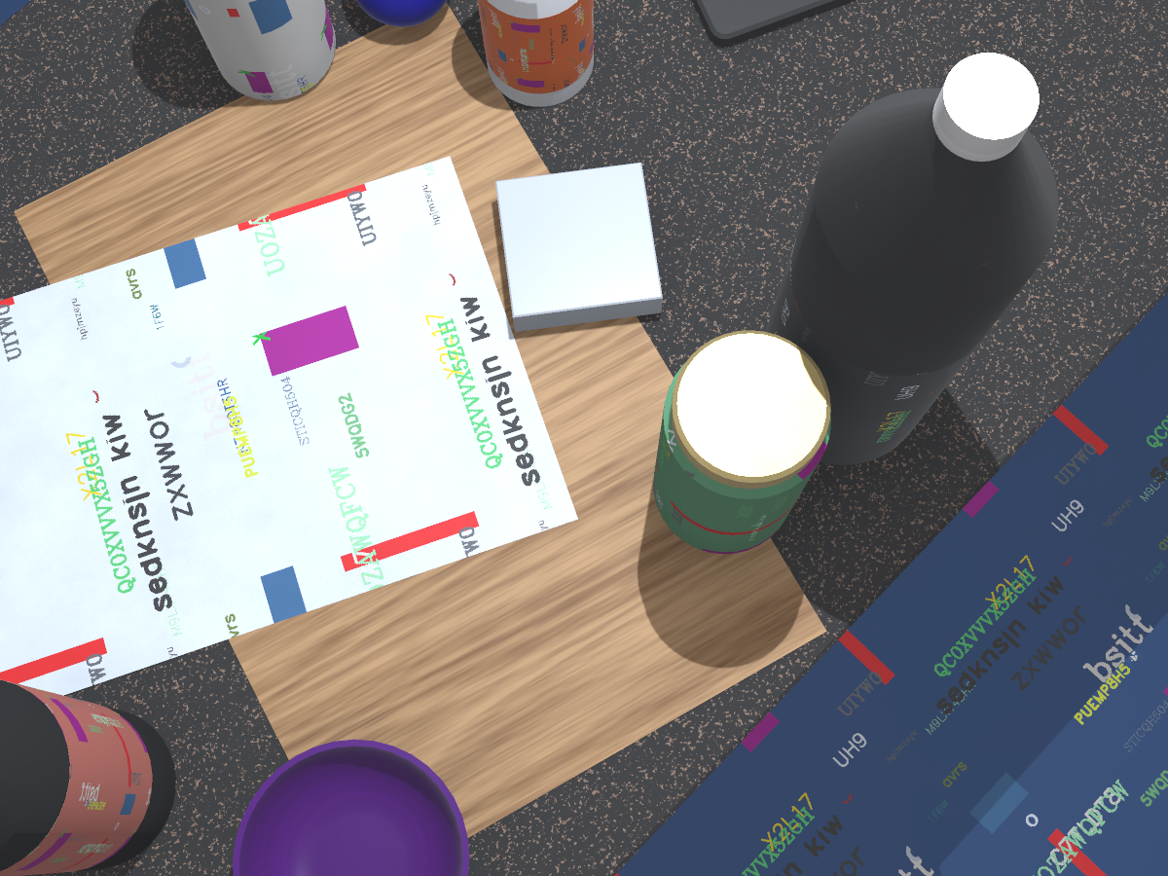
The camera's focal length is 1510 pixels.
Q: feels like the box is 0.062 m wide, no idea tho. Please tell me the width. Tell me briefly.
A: 0.075 m
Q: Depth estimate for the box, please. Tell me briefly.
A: Its depth is about 0.768 m.
